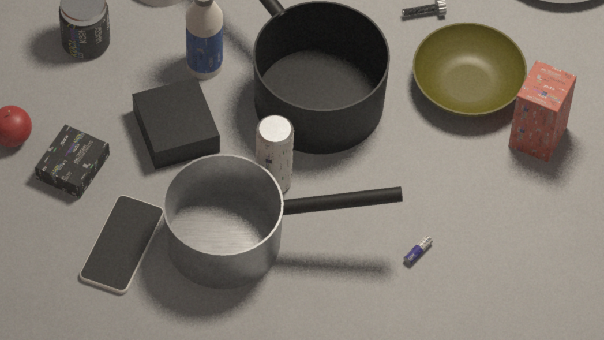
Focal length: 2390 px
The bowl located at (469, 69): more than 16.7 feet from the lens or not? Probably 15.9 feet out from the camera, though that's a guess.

No

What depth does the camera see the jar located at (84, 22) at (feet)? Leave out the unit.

11.6

